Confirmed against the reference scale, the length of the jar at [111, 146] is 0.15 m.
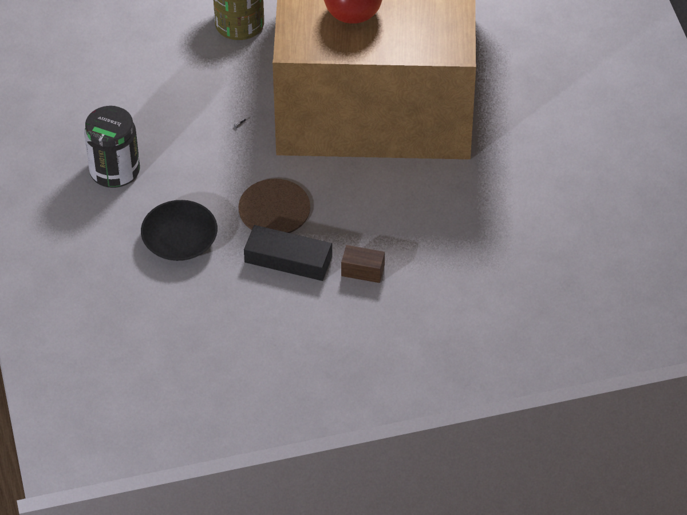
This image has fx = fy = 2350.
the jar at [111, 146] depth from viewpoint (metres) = 4.15
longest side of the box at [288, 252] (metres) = 0.15
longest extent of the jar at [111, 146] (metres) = 0.15
